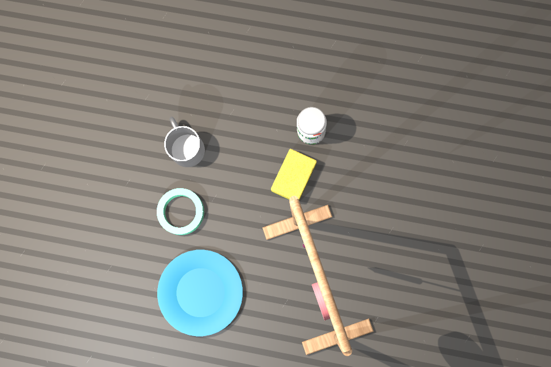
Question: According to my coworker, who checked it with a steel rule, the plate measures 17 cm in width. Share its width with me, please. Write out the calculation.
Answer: Physical size = 17.0 cm (as stated)
There's nothing to calculate: the width is 17.0 cm.
